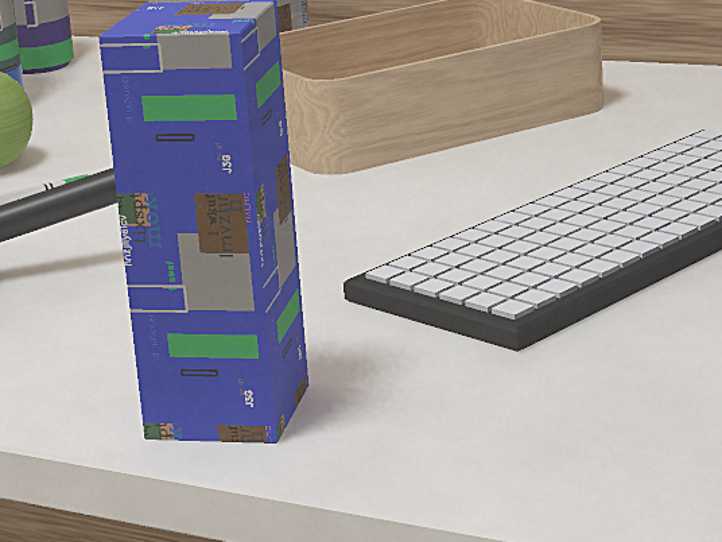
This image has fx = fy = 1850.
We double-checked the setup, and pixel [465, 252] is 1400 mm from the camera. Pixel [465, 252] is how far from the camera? 1400 mm
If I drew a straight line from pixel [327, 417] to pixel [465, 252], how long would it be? 254 mm
